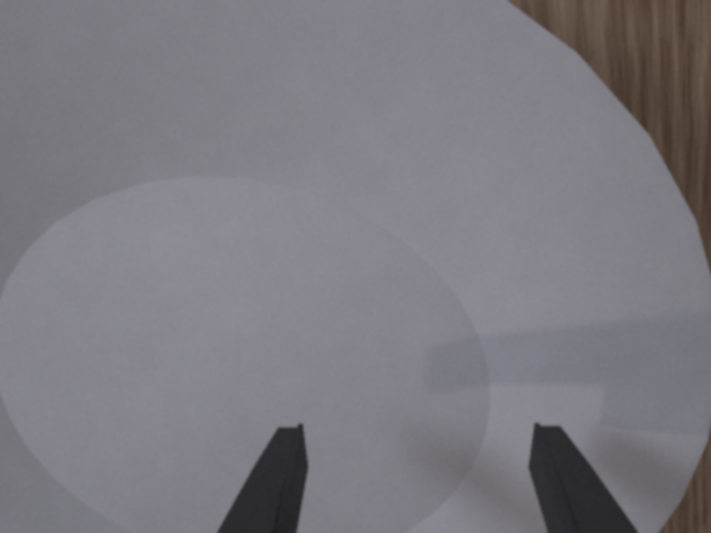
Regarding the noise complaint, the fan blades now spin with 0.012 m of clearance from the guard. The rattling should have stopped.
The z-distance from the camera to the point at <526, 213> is 0.12 m.
